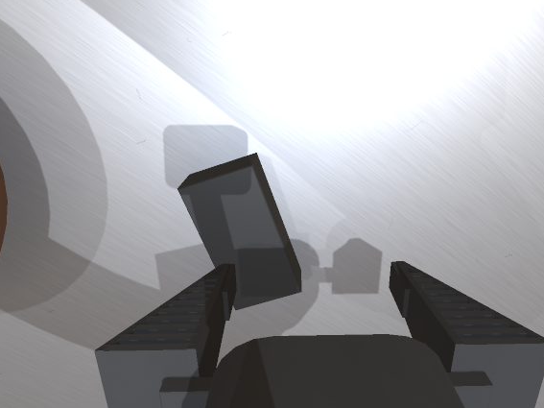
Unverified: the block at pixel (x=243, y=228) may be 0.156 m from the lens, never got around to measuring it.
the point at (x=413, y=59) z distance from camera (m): 0.182
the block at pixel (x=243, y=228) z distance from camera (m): 0.197
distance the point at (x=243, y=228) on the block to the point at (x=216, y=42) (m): 0.096
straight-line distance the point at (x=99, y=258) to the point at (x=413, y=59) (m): 0.219
